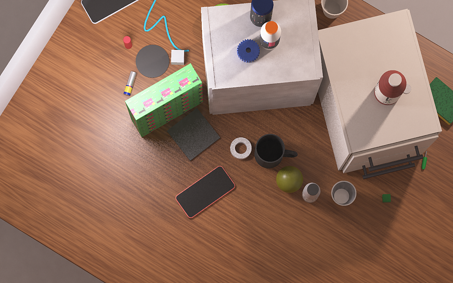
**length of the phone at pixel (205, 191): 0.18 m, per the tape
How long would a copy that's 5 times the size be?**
That comes to 0.9 m.

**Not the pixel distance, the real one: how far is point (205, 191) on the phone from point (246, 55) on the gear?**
It comes to 0.59 m.

